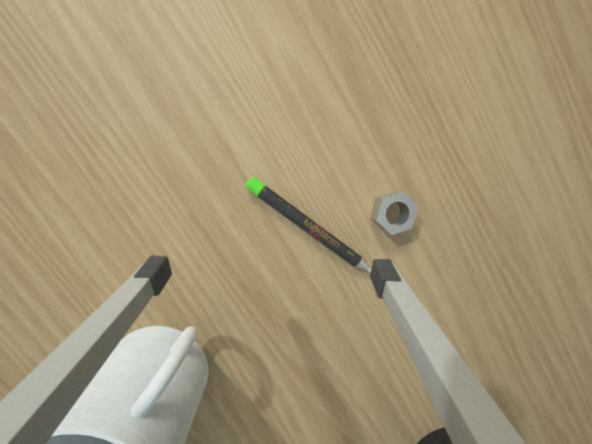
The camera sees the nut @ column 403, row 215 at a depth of 22.6 centimetres.
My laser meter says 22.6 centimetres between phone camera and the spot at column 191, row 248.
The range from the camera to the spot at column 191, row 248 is 22.6 centimetres.
